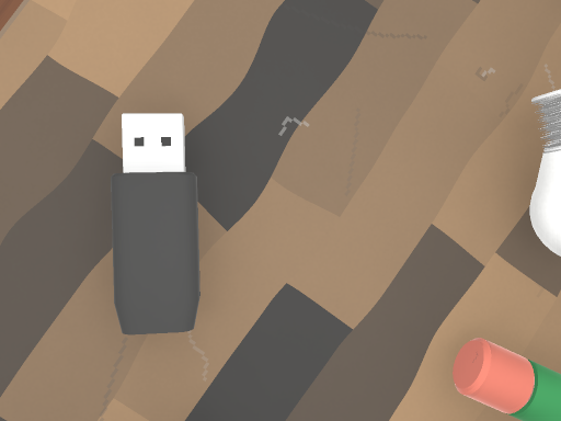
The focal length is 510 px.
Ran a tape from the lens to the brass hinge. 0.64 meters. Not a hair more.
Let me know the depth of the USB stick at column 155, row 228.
0.099 meters
